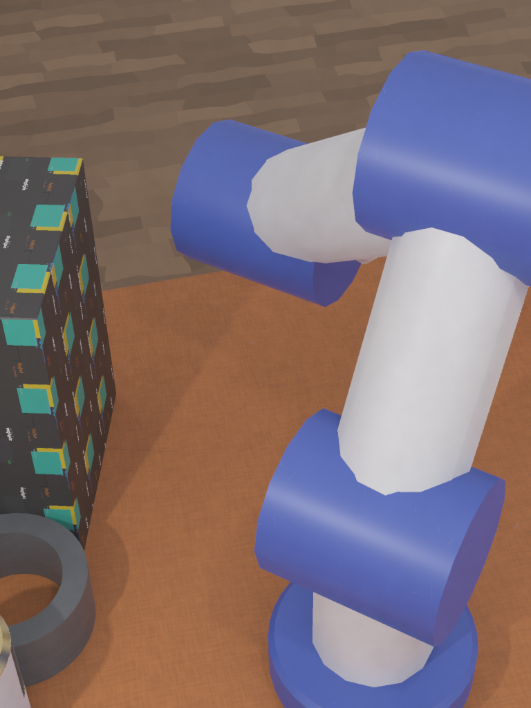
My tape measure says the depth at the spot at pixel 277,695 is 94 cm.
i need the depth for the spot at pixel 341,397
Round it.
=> 117 cm.
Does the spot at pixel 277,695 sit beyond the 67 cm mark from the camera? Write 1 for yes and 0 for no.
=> 1
